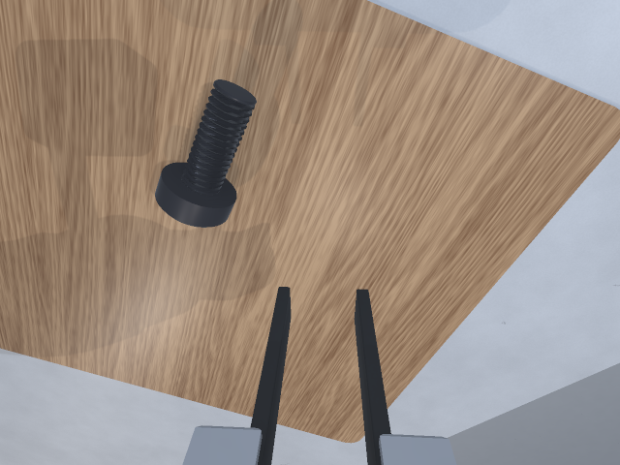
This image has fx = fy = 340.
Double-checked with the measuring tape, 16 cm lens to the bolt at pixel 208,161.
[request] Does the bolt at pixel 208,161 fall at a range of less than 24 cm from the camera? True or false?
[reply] True.
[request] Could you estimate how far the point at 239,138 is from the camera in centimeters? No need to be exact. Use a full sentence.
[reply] The range from the camera to the point at 239,138 is 16 cm.
